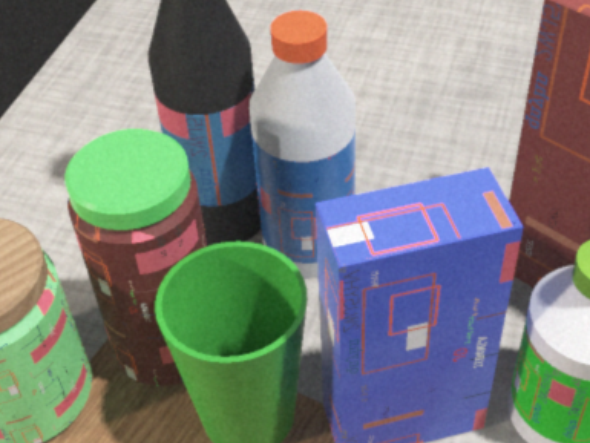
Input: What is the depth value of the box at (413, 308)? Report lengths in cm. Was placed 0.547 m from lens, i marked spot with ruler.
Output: 54.7 cm.
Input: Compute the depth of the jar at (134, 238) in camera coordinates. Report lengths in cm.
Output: 58.5 cm.
